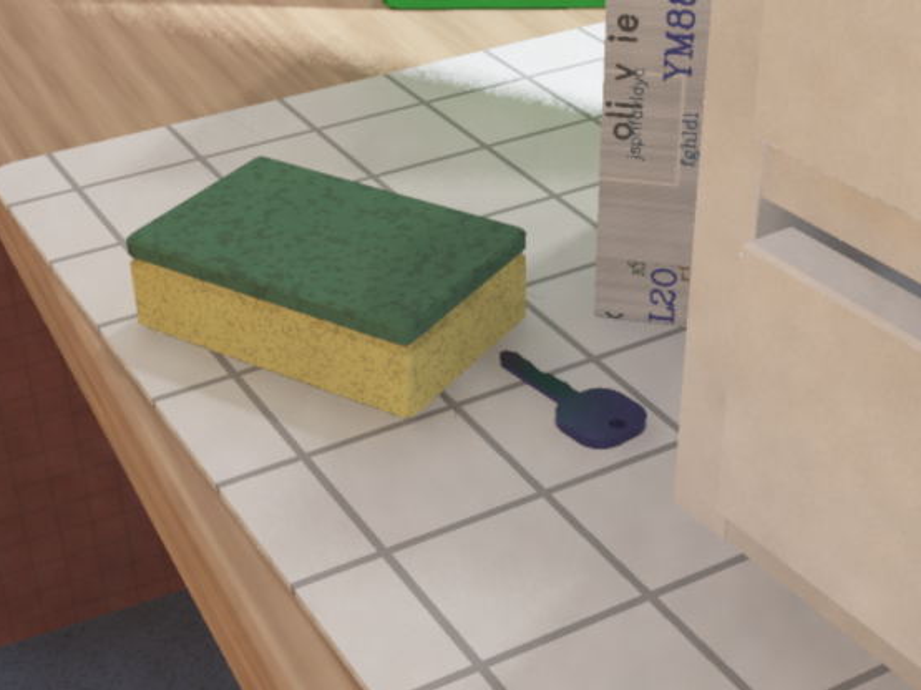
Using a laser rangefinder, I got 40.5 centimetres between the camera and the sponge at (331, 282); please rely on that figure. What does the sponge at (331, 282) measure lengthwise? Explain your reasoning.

Distance = 40.5 cm, as given
Edges: (135, 232), (504, 334)
Span in the image = √((504 − 135)² + (334 − 232)²) = 383 px
Focal length ≈ 1600 px
Physical span = distance × span in the image ÷ focal length = 40.5 × 383 ÷ 1600 = 9.7 cm
